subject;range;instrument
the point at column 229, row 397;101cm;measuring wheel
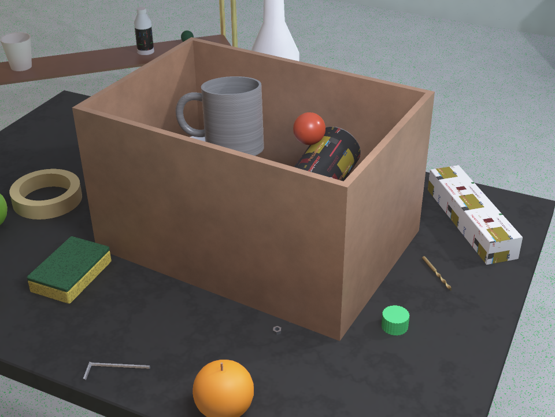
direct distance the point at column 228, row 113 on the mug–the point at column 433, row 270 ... 42.6cm.
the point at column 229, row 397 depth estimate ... 101cm.
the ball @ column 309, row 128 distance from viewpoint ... 125.8cm.
